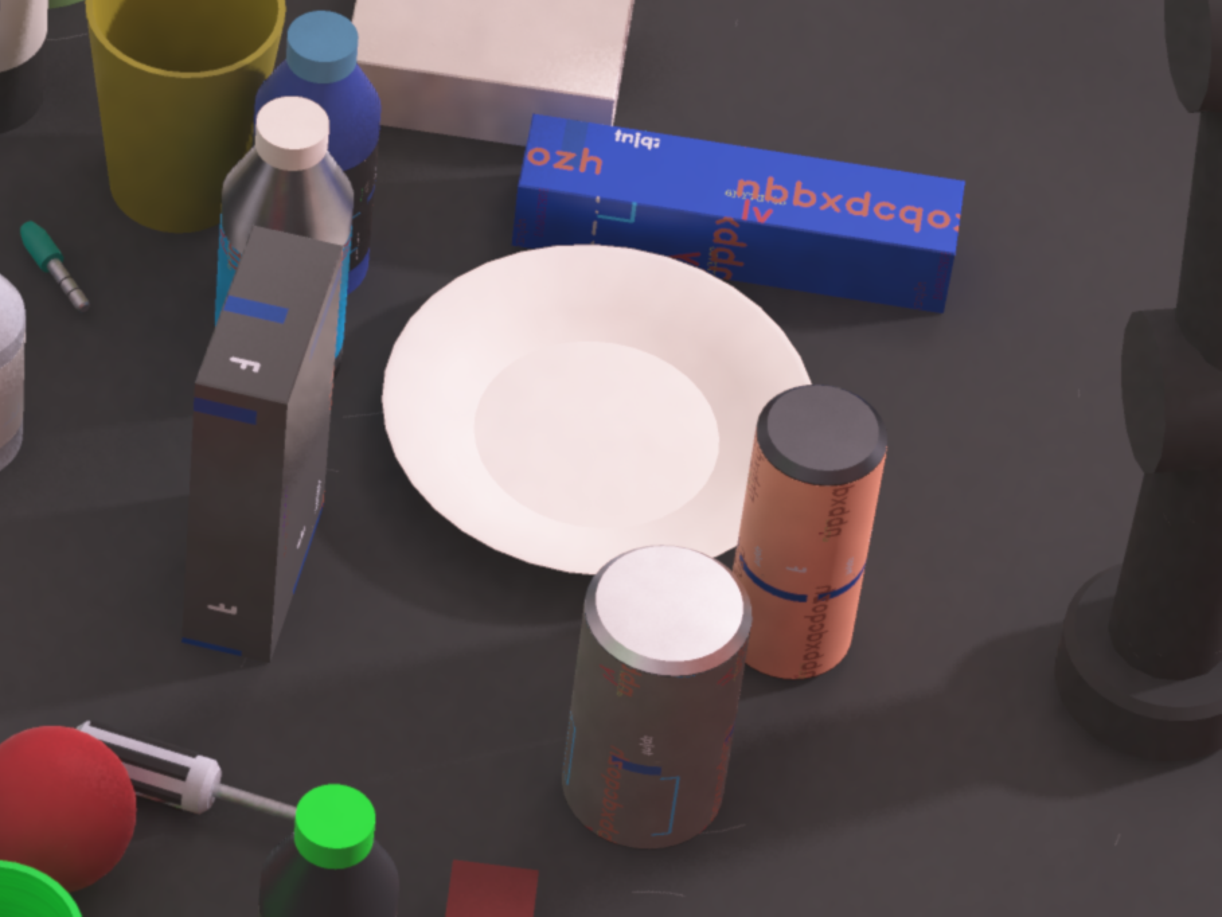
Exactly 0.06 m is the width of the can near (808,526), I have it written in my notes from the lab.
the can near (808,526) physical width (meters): 0.06
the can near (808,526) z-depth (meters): 2.77
